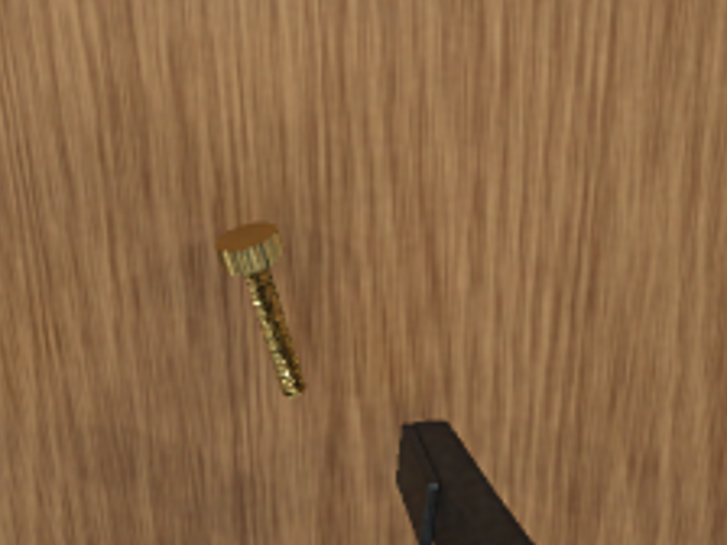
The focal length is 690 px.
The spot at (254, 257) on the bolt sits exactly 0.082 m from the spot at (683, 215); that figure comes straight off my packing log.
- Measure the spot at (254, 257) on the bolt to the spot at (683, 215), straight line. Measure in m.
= 0.082
